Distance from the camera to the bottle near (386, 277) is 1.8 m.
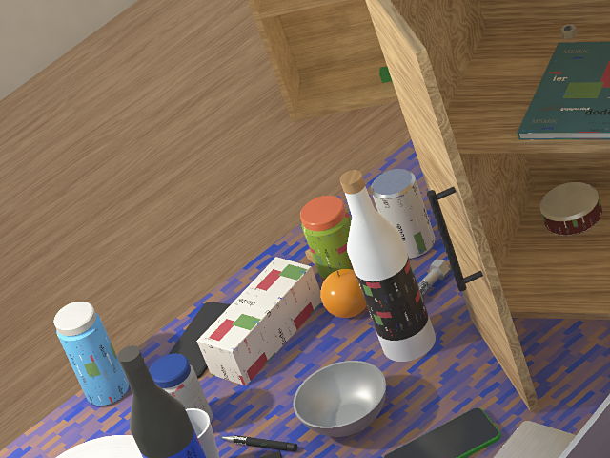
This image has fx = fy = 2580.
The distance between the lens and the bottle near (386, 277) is 1.8 m.
